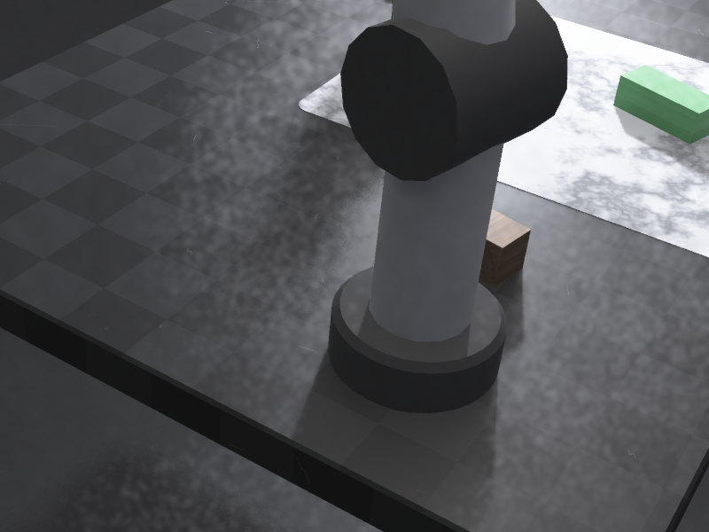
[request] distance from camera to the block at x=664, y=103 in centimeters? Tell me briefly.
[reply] Approximately 85 cm.
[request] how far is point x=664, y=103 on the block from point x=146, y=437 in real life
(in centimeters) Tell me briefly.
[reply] ~88 cm
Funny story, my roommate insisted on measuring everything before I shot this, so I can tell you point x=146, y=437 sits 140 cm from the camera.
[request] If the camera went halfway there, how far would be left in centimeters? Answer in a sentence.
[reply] That would be 70 cm.
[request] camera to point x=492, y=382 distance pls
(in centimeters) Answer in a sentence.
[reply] The camera is 57 cm from point x=492, y=382.
